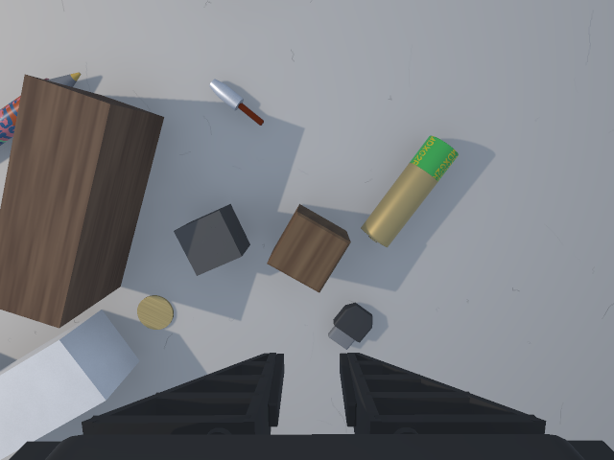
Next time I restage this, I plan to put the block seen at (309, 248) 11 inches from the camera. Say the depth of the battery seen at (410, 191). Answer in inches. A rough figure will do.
9 inches
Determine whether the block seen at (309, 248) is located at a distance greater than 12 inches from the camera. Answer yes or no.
No
